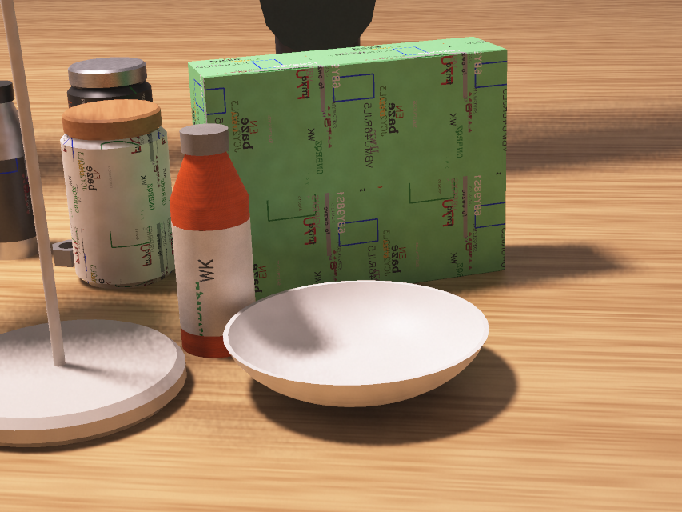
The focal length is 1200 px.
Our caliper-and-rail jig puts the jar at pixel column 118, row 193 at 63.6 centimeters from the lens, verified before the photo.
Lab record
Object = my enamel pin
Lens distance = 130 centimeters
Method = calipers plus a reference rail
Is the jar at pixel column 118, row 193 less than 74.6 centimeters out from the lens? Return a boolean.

True

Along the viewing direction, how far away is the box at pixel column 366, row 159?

61.9 centimeters

